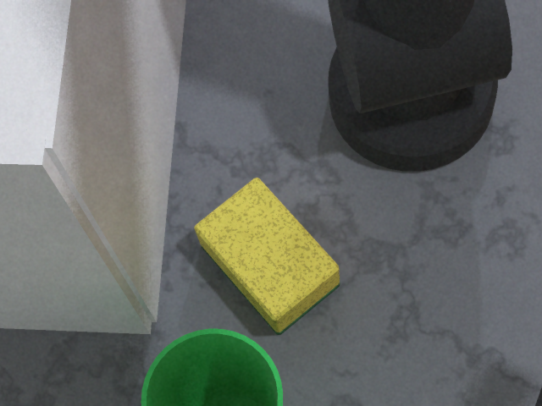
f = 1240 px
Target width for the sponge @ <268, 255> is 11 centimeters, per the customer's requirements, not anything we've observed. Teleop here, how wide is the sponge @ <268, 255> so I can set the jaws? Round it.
6 centimeters
